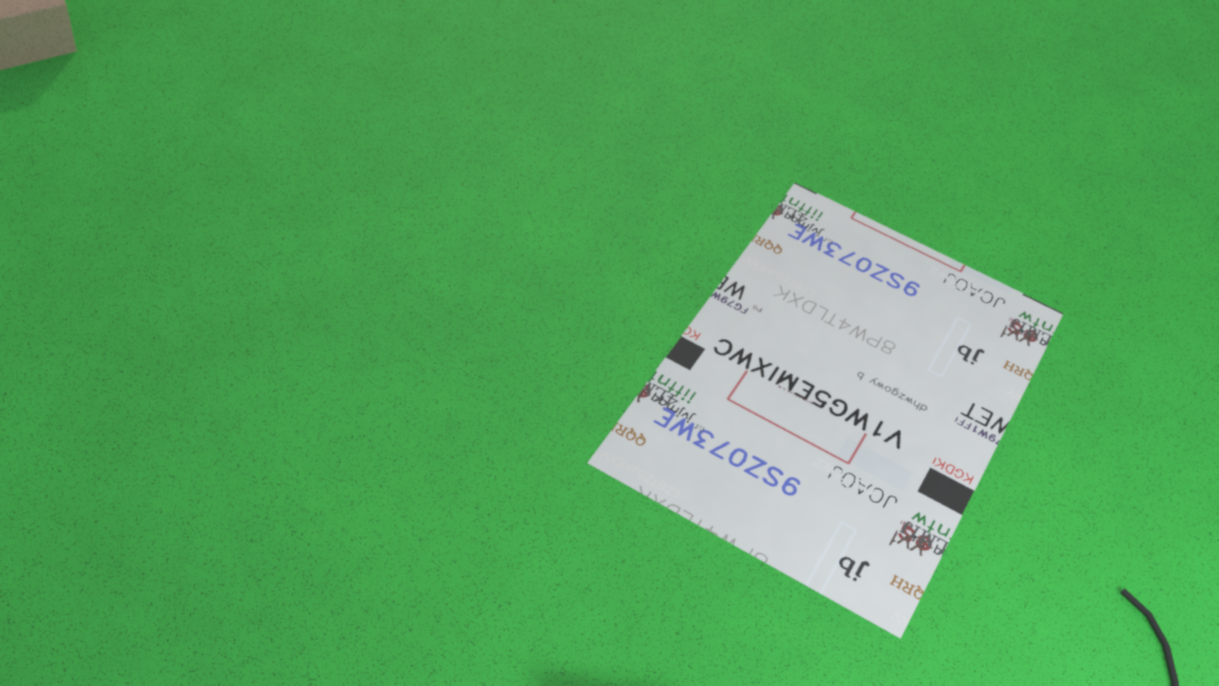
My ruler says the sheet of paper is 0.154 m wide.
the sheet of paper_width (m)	0.154
